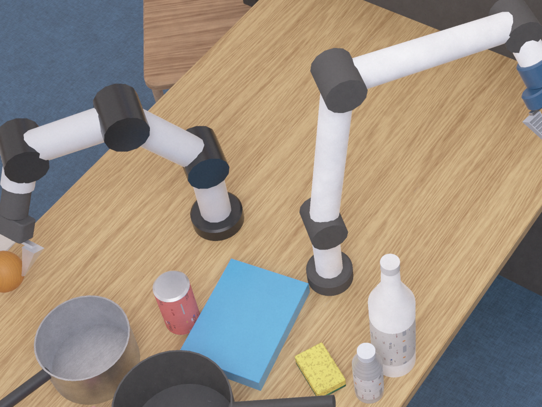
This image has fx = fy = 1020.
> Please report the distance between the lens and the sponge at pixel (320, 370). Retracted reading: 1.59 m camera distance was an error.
The depth at the sponge at pixel (320, 370) is 1.76 m.
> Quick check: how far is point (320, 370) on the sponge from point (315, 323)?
A string stretched from point (320, 370) on the sponge to point (315, 323) would measure 0.11 m.
